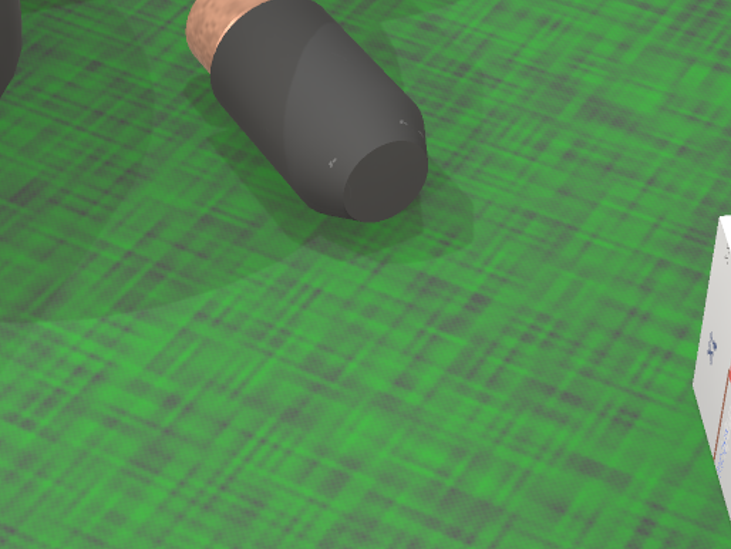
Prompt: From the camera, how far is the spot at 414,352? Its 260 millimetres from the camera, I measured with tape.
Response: 260 millimetres.

